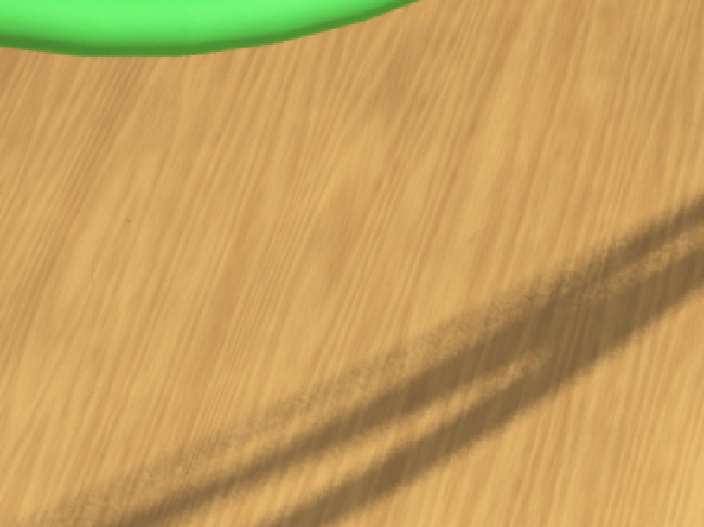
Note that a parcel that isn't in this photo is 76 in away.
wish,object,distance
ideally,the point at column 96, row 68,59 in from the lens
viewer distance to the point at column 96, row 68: 48.5 in
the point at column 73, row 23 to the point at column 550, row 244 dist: 11.5 in
